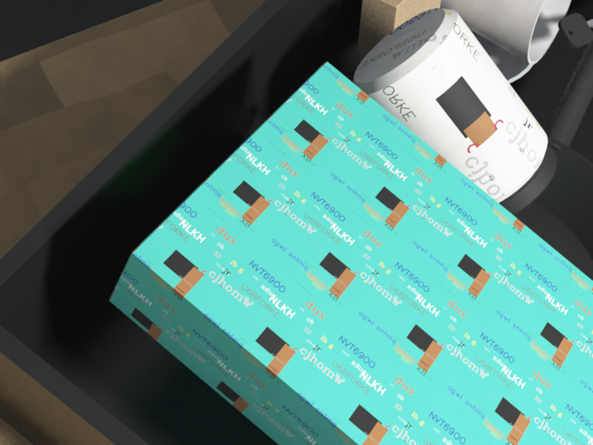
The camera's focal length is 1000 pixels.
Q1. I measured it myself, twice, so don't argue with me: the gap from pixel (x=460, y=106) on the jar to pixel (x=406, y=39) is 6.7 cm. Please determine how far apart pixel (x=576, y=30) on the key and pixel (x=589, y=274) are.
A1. 21.5 cm

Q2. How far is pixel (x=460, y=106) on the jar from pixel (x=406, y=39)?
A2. Using the given value, 6.7 cm.

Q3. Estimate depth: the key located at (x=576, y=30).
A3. That's 86.7 cm.

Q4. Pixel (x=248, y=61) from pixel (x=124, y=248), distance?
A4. 17.3 cm

